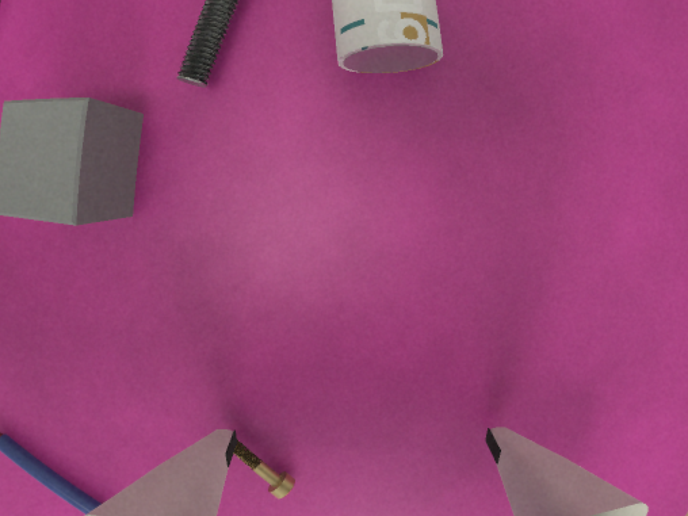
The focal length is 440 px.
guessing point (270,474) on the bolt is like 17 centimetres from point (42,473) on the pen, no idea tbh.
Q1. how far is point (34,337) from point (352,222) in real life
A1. 15.5 centimetres

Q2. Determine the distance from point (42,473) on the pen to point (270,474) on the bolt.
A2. 12.8 centimetres

